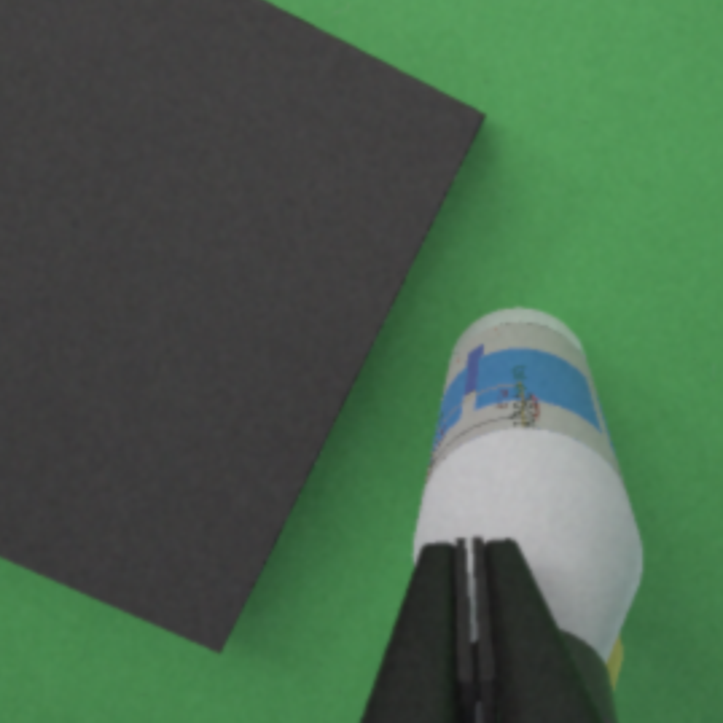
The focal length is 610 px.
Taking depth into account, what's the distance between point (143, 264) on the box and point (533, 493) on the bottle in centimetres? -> 16.1 cm.
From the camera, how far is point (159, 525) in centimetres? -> 27.9 cm.
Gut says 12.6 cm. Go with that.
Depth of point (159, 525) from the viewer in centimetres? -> 27.9 cm.
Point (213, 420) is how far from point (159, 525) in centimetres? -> 5.7 cm.
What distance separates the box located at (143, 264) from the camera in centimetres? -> 23 cm.
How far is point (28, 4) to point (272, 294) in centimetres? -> 11.9 cm.
